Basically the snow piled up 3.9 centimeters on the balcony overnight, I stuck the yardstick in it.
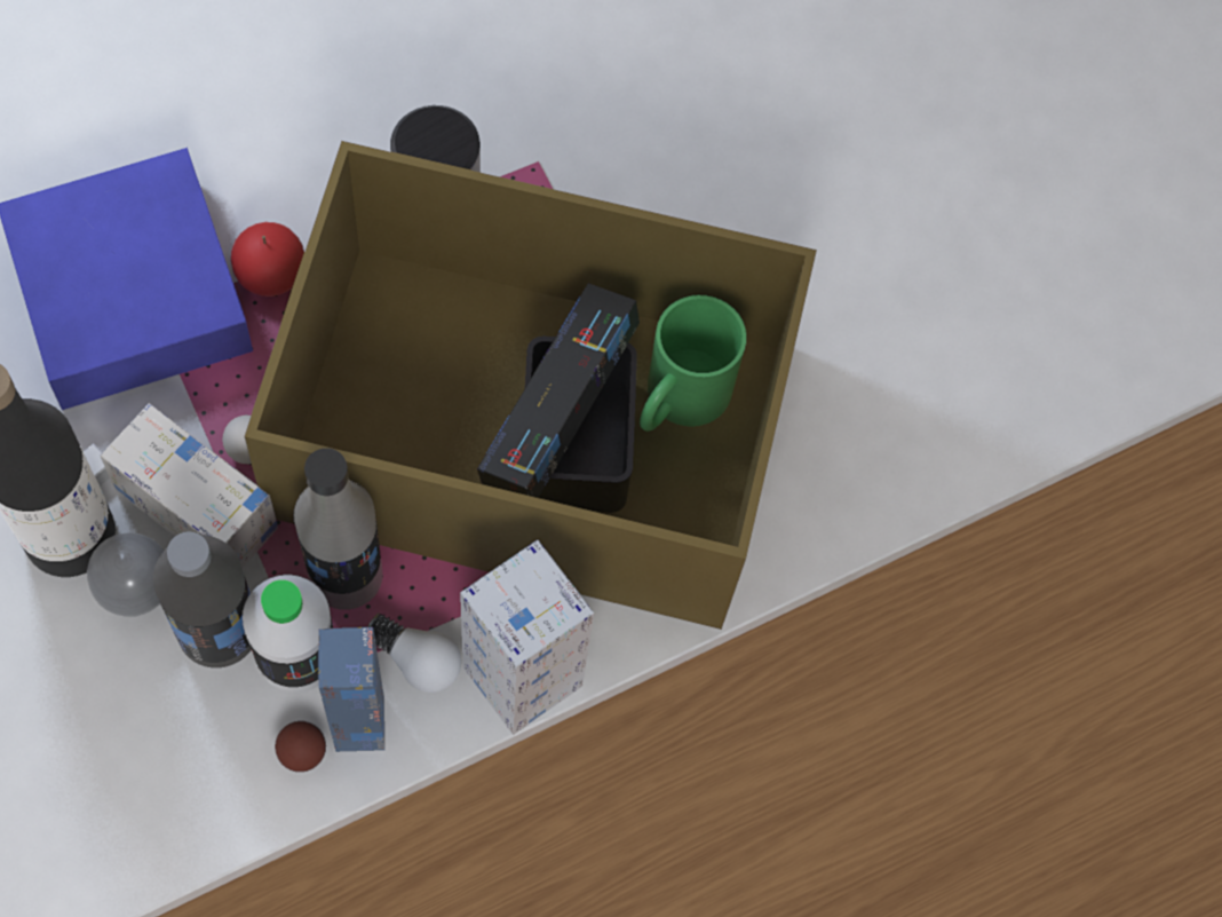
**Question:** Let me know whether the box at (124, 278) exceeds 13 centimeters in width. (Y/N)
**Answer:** Y

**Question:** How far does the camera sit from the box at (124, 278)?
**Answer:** 173 centimeters

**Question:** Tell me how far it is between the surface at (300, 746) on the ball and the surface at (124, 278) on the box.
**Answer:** 42 centimeters

